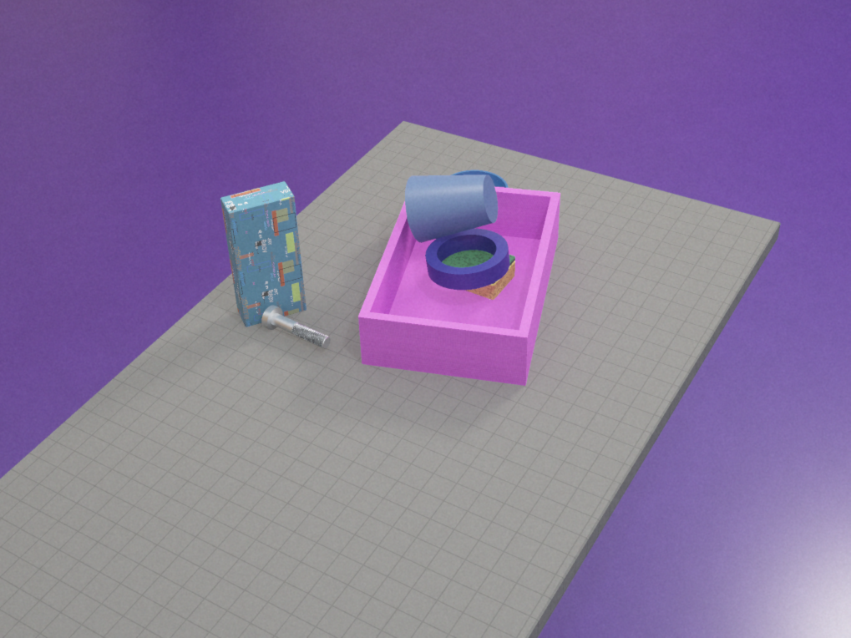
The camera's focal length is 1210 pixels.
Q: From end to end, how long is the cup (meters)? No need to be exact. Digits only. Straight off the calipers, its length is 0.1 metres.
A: 0.1
